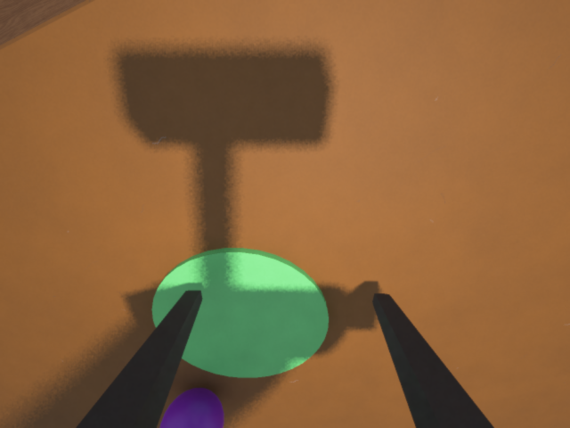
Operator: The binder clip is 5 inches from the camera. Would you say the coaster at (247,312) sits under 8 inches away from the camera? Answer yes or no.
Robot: Yes
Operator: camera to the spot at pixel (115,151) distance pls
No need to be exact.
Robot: Approximately 4 inches
